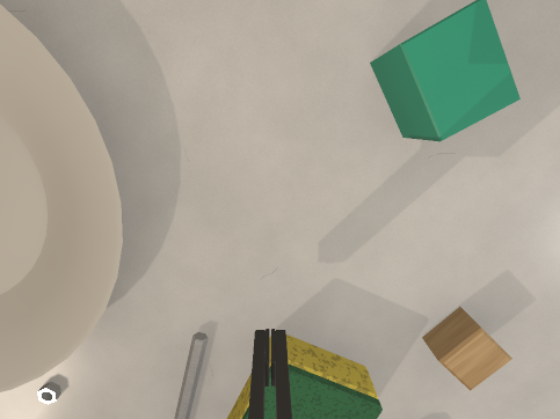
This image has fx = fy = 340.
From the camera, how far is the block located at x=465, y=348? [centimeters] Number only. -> 16.3
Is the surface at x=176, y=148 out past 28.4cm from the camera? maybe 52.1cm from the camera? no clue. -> Nope
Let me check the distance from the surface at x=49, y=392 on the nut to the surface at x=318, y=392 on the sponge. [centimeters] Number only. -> 15.4
